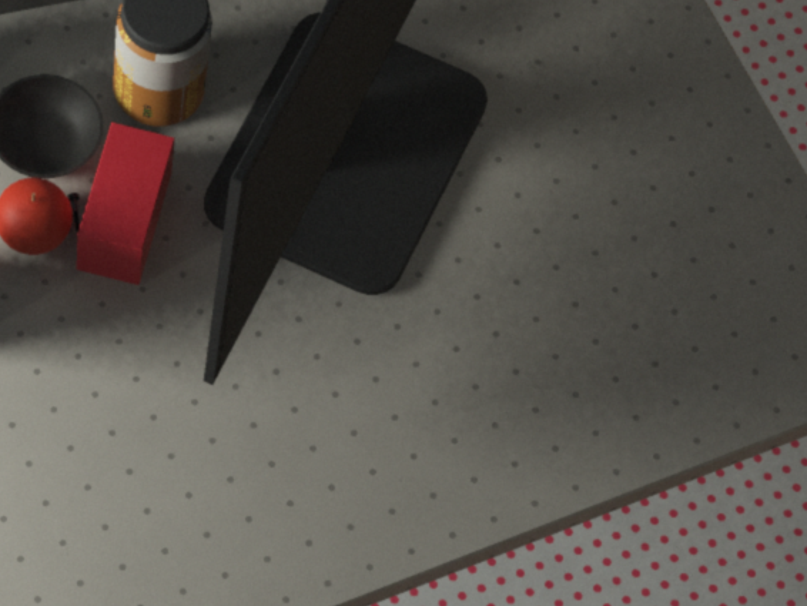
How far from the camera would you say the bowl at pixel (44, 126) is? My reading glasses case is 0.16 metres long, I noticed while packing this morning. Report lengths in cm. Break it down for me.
Real size ≈ 9.0 cm
Endpoints: (6, 164), (84, 87)
Size in pixels = √((84 - 6)² + (164 - 87)²) = 110 px
Focal length ≈ 3080 px
Distance = focal length · real size / size in pixels = 3080 · 9.0 / 110 = 252.0 cm
